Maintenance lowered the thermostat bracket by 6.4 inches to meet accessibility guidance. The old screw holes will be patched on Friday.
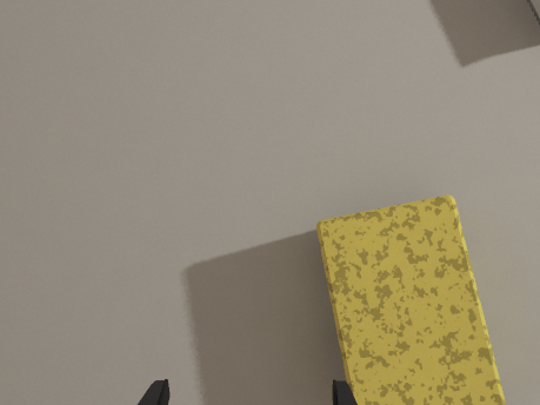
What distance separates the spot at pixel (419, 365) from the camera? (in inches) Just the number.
10.7

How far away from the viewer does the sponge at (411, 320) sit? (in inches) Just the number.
10.8

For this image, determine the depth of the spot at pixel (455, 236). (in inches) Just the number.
10.9

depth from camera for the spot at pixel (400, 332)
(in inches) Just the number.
10.8

